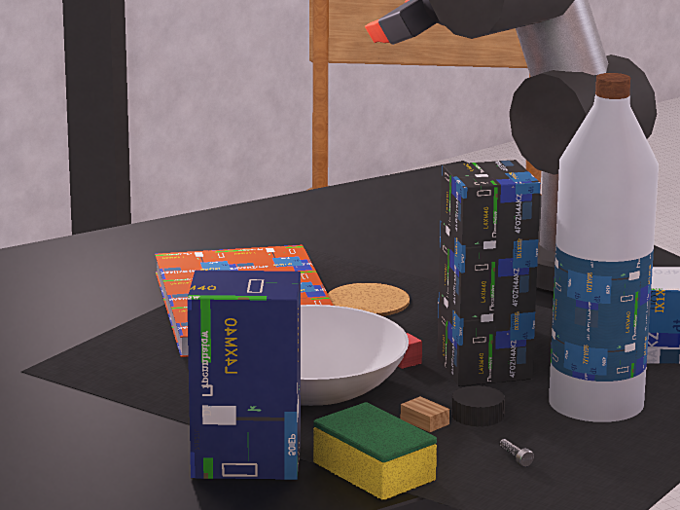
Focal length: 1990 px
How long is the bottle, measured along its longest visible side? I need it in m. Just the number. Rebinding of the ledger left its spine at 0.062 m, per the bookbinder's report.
0.32
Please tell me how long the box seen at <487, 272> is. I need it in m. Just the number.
0.21
